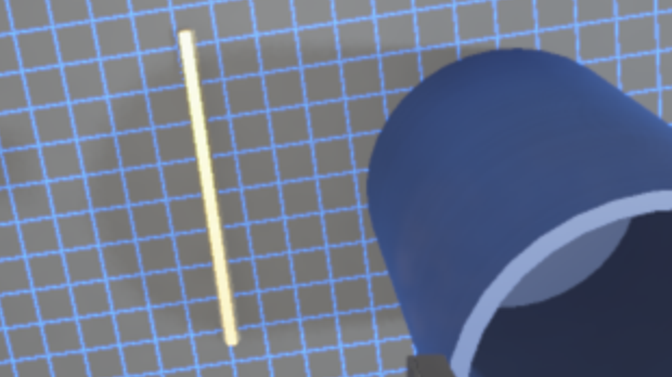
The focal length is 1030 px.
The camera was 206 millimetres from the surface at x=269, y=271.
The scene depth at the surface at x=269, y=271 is 206 millimetres.
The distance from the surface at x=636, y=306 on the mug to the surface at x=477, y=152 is 56 millimetres.
